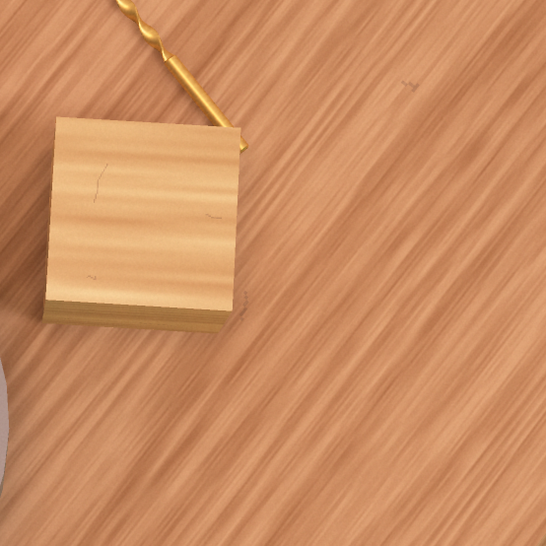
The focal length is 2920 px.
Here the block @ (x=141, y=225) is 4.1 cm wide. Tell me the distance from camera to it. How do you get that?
Real size ≈ 4.1 cm, as given
Opposite edges: (49, 220), (236, 231)
Size in the image = √((236 - 49)² + (231 - 220)²) = 187 px
Distance = focal length · real size / size in the image = 2920 · 4.1 / 187 = 64.0 cm
